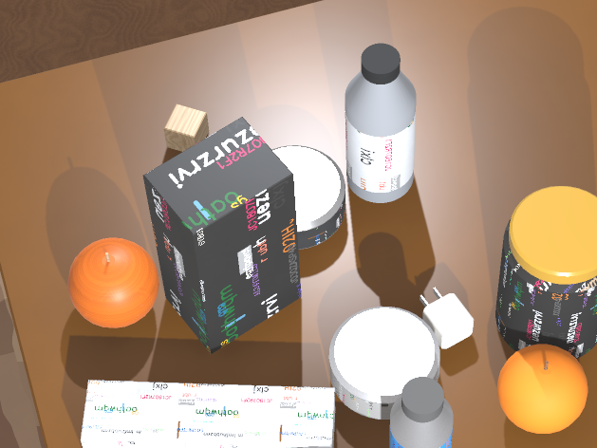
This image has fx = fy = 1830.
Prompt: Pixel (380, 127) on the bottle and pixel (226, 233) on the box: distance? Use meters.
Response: 0.17 m

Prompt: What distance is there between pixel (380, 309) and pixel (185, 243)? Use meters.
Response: 0.18 m

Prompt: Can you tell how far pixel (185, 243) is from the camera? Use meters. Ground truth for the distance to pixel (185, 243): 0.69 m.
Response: 0.69 m

